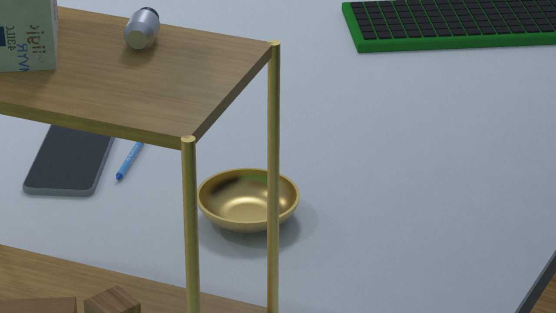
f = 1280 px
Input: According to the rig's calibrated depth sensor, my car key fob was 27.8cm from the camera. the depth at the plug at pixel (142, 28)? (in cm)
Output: 97.3
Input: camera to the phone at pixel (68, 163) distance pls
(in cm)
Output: 135
